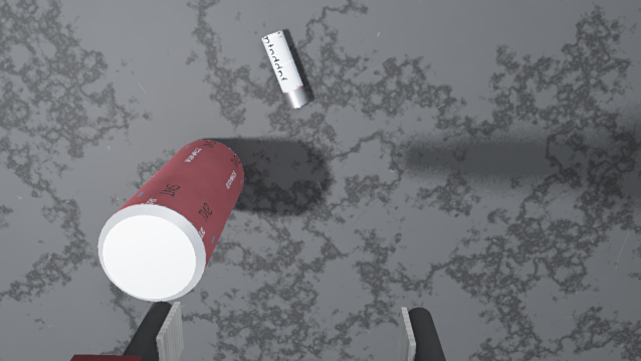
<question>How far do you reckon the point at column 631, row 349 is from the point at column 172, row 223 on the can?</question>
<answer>38.6 centimeters.</answer>
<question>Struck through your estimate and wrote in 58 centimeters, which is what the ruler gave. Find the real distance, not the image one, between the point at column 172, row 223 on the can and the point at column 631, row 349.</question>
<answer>58 centimeters.</answer>
